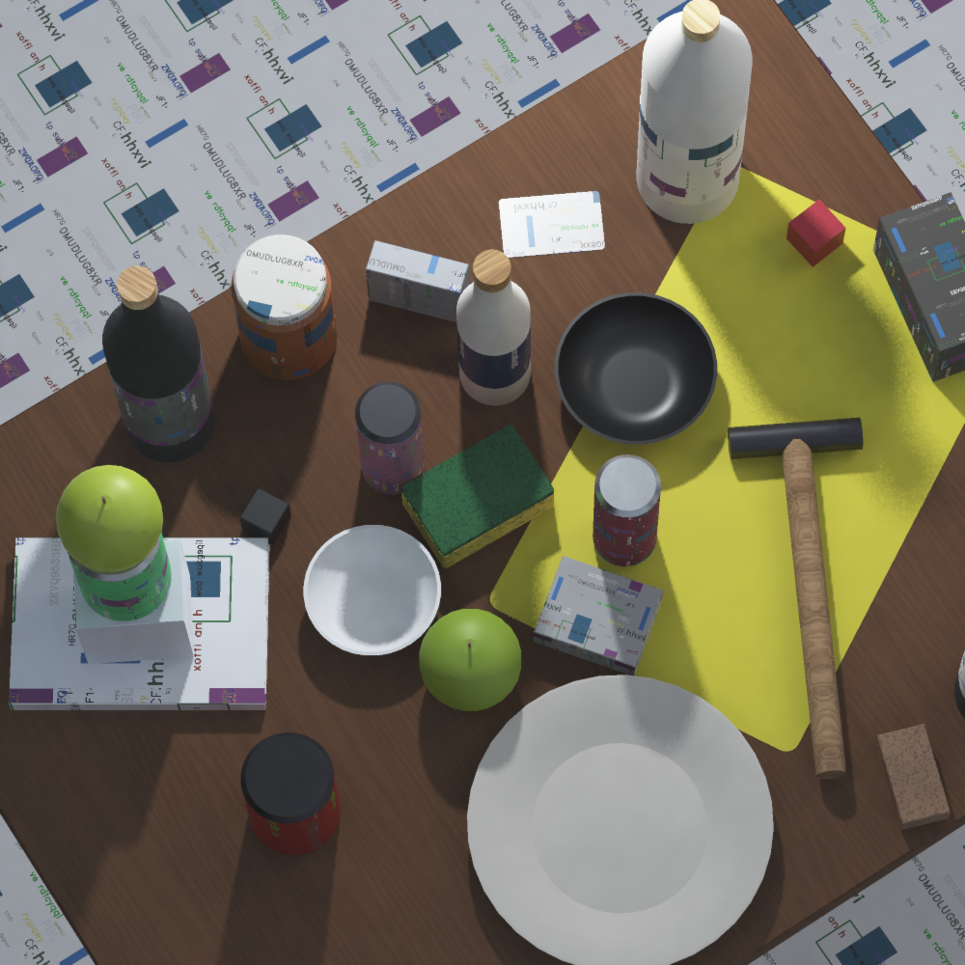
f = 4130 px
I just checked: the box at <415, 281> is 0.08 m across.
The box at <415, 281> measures 0.08 m across.
